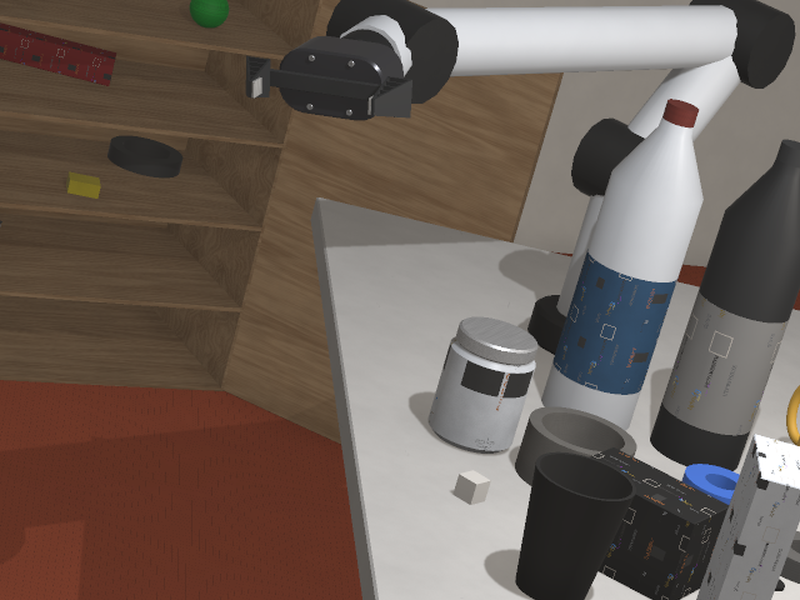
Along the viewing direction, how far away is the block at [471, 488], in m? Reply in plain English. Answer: I'd estimate 2.04 m.
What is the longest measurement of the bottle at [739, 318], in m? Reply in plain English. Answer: That's around 0.31 m.
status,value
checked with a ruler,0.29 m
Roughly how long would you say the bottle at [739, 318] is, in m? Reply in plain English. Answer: It's 0.29 m long.
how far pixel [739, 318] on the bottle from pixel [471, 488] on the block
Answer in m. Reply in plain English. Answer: Straight line: 0.3 m.
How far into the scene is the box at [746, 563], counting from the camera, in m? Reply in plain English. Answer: The depth is 1.69 m.
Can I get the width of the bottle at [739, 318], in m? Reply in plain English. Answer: 0.08 m wide.
